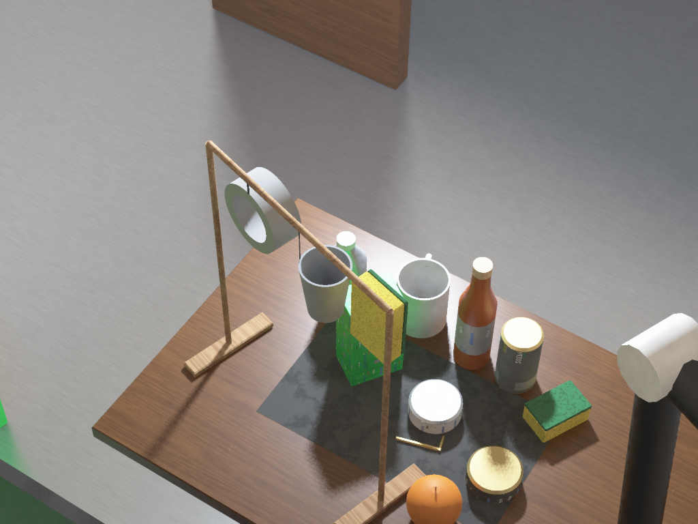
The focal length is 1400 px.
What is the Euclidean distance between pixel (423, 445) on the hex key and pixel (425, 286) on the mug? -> 0.29 meters.
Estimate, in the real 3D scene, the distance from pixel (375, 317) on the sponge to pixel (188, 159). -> 1.99 meters.
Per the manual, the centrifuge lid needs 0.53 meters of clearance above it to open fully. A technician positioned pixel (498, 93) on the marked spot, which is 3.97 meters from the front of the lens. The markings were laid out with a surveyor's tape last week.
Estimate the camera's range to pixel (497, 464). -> 2.17 meters.
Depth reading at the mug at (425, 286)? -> 2.4 meters.
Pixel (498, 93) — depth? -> 3.97 meters.
